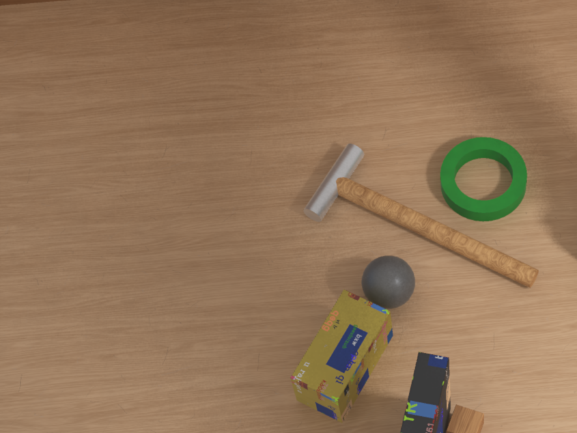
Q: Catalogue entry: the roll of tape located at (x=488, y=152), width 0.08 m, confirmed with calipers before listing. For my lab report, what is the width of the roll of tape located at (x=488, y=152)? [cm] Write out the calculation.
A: Real span ≈ 8.0 cm (as stated)
There's nothing to calculate: the width is 8.0 cm.
